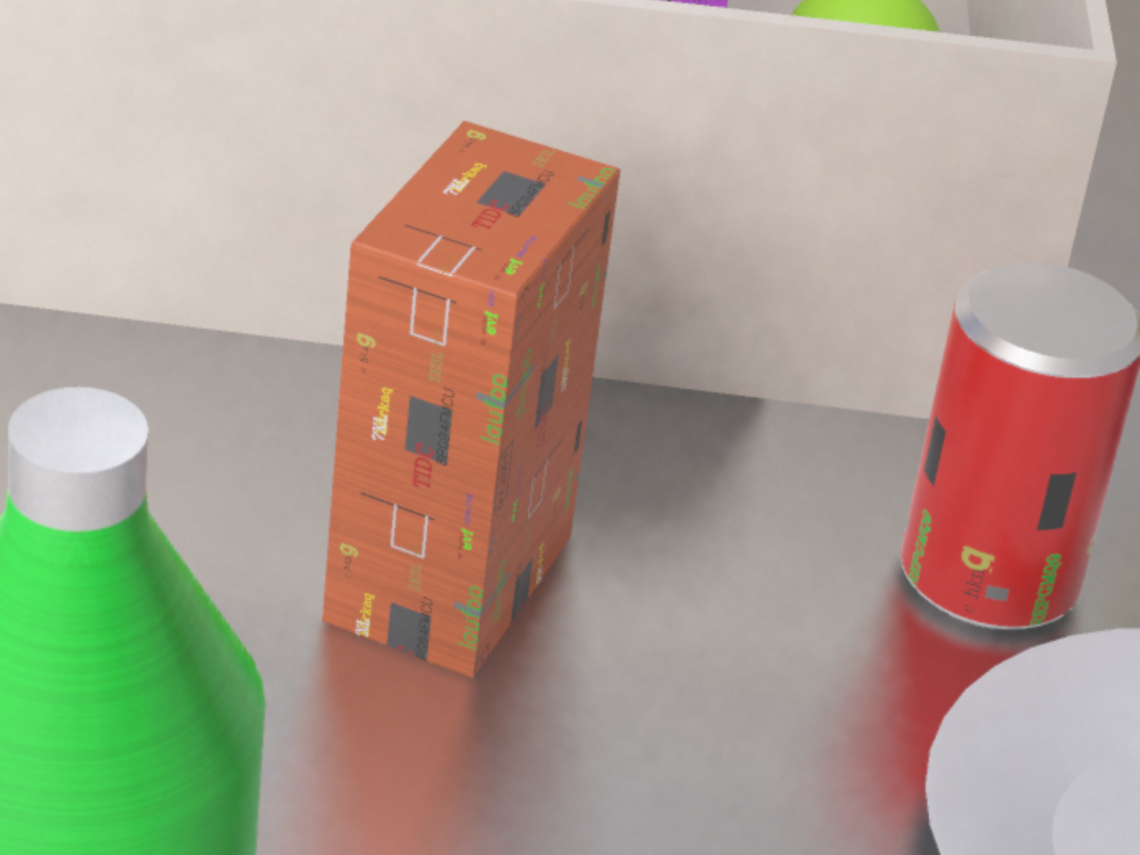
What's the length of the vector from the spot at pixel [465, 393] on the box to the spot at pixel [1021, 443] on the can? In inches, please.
7.9
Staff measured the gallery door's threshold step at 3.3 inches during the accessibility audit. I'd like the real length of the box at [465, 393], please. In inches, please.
7.4
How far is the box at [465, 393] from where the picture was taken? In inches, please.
38.2
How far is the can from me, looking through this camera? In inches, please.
40.1
